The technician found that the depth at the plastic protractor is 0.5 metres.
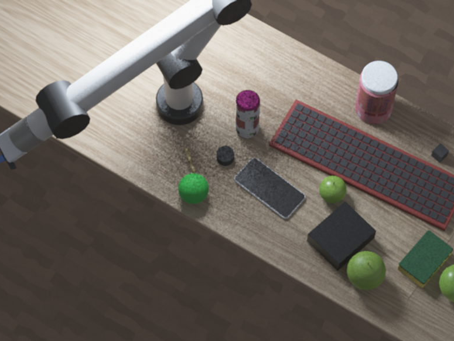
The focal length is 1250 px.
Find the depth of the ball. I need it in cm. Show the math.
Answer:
True span ≈ 6.5 cm
Edges: (180, 181), (207, 195)
Apparent span = √((207 - 180)² + (195 - 181)²) = 30 px
Depth = focal length · true span / apparent span = 1250 · 6.5 / 30 = 270.8 cm
